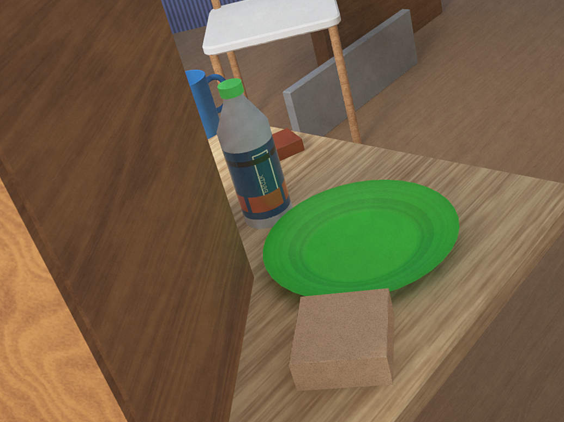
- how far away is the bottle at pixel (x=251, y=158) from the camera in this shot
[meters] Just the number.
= 0.911
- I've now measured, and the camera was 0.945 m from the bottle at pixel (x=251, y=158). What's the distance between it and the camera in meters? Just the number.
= 0.945
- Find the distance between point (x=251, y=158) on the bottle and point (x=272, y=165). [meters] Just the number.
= 0.034
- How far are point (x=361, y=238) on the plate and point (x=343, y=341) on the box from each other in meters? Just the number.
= 0.221
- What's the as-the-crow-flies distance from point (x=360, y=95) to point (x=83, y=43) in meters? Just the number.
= 2.322
